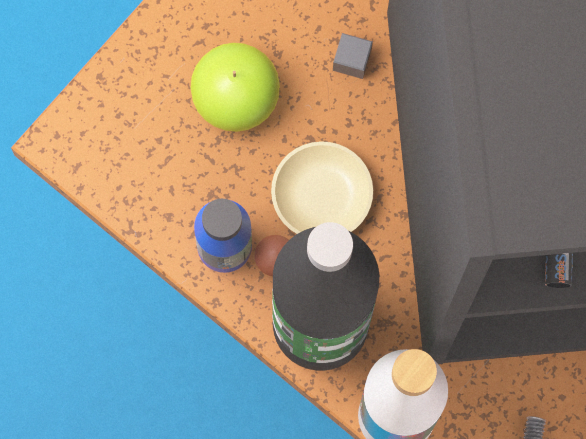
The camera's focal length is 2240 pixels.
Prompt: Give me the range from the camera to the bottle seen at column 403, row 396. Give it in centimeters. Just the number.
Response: 156

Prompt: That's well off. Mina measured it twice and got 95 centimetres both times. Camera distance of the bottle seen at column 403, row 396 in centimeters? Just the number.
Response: 95

